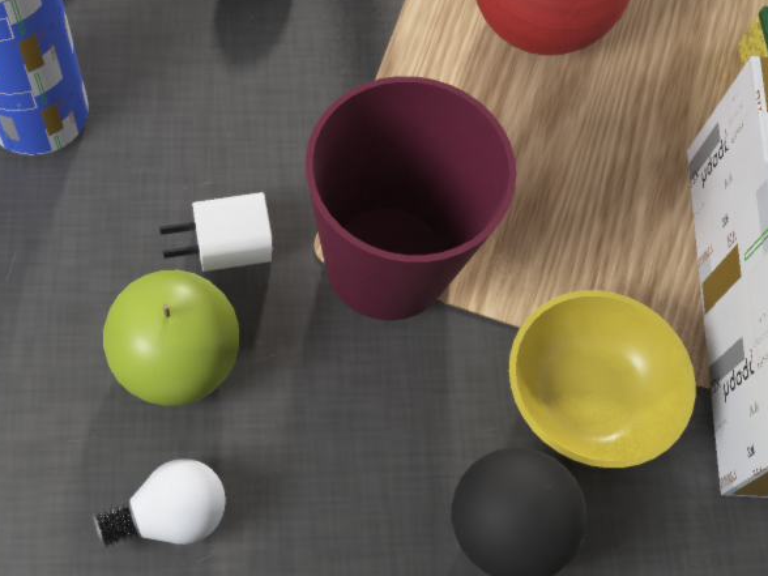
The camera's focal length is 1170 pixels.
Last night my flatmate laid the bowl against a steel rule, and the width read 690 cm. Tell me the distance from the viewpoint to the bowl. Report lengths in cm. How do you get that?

690 cm can't be right, so I'll go by the picture.
Actual span: about 8.3 cm
Edge pixels: (510, 378), (694, 378)
Span in pixels = 694 - 510 = 184 px
Distance = focal length * actual span / span in pixels = 1170 * 8.3 / 184 = 52.8 cm
